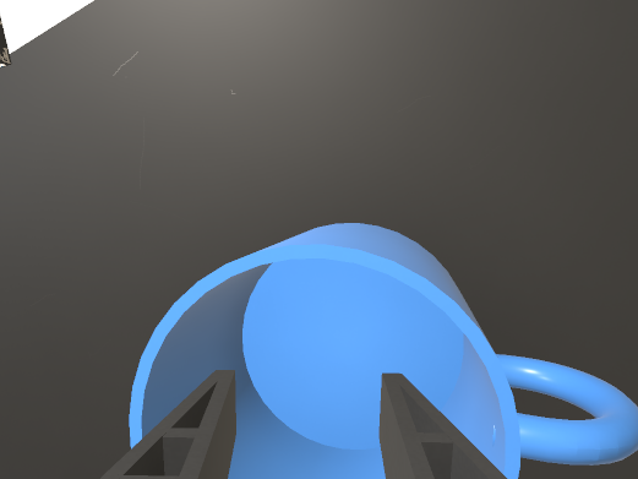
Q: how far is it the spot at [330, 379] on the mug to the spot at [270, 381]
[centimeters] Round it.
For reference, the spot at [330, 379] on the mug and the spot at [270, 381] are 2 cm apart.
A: 2 cm
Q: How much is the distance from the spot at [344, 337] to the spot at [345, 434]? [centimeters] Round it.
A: 3 cm
